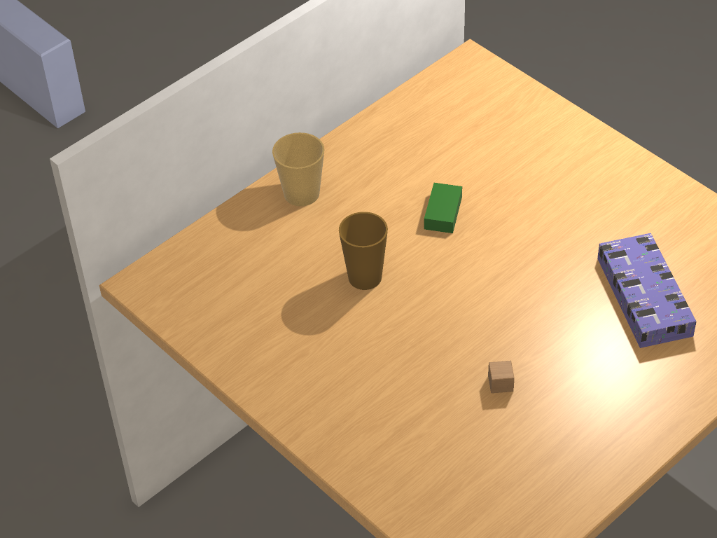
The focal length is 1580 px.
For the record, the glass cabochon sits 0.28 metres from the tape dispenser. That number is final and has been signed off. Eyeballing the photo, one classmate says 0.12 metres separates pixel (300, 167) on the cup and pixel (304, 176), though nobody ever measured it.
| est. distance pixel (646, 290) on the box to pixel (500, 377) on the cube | 0.28 metres. |
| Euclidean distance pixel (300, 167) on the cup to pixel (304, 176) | 0.08 metres. |
